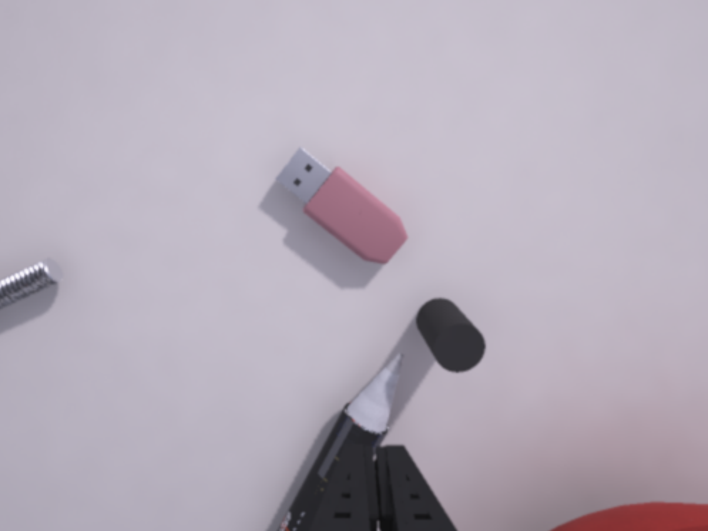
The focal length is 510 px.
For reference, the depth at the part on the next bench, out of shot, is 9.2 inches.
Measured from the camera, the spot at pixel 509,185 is 6.4 inches away.
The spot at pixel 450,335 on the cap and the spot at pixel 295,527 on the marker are 3.3 inches apart.
